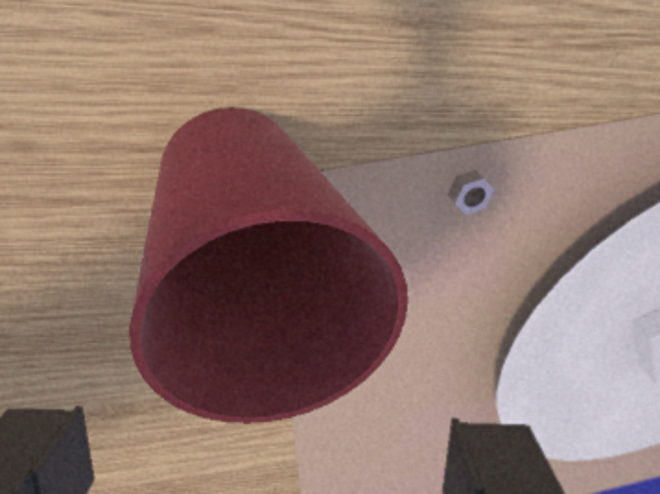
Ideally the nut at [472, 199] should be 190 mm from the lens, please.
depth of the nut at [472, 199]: 275 mm
